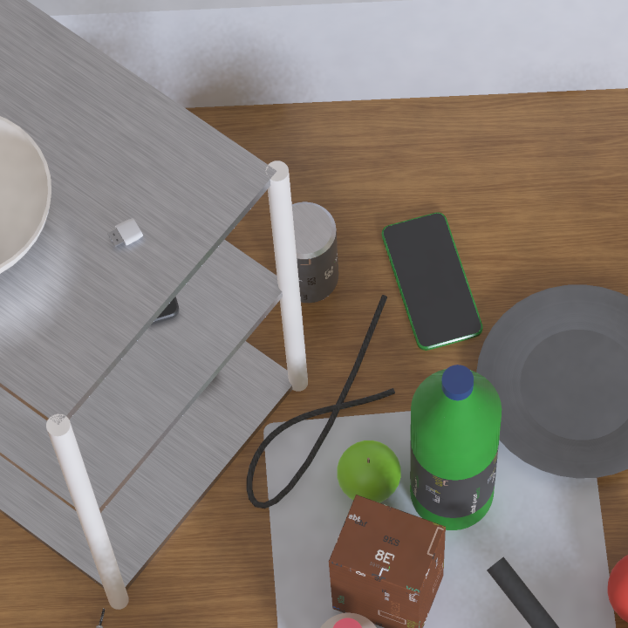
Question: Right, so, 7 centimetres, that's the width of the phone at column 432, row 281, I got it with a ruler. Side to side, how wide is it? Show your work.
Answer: Physical span ≈ 7.0 cm, as given
There's nothing to calculate: the width is 7.0 cm.
